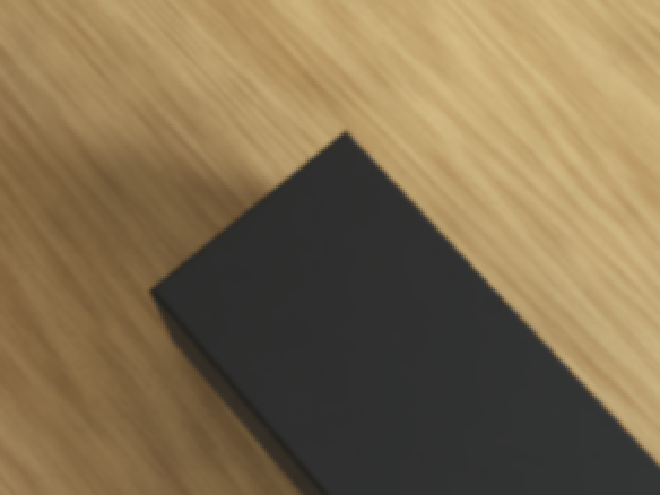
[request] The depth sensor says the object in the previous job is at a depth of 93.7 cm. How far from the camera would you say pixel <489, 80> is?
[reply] roughly 22.6 cm
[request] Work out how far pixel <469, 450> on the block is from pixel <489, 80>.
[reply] roughly 8.9 cm
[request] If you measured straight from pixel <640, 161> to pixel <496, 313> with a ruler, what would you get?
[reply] roughly 7 cm
